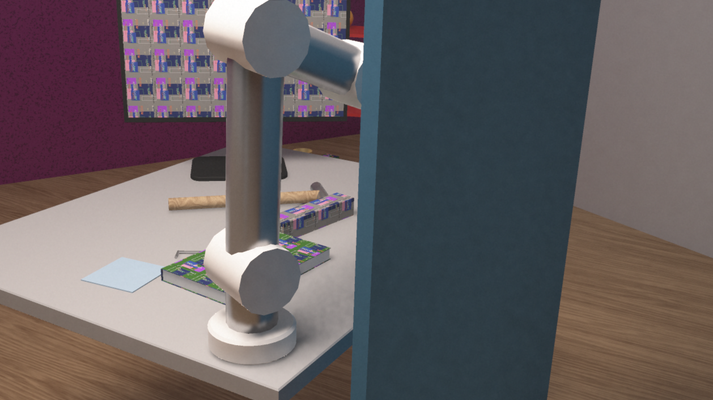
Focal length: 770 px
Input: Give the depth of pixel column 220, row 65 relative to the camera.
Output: approx. 68 inches
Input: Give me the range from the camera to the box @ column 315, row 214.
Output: approx. 57.5 inches
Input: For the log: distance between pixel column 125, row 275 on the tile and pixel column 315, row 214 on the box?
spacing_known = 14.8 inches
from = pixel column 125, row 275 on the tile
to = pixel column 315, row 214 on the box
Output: 14.8 inches
